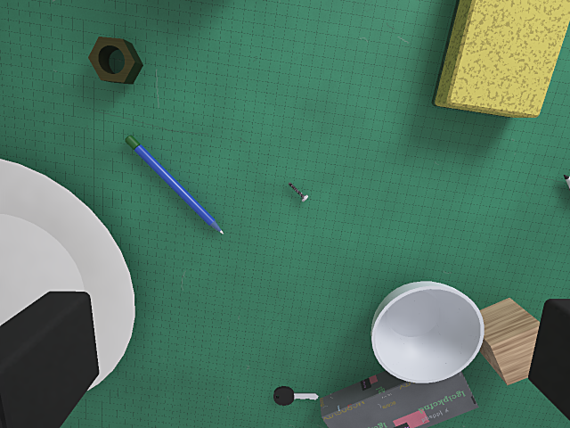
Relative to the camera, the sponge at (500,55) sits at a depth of 26 centimetres.
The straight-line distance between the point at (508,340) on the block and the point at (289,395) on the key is 22 centimetres.
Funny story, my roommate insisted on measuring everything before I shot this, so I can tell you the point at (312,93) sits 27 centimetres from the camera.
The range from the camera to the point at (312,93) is 27 centimetres.
